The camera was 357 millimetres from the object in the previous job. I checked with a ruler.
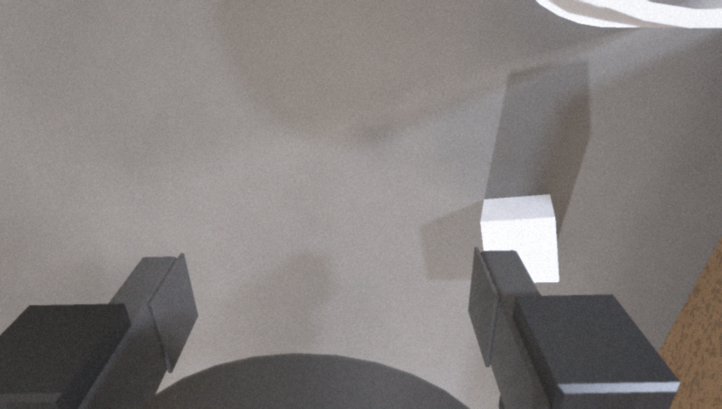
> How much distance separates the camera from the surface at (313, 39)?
approximately 194 millimetres
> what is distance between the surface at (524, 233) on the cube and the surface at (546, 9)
approximately 80 millimetres
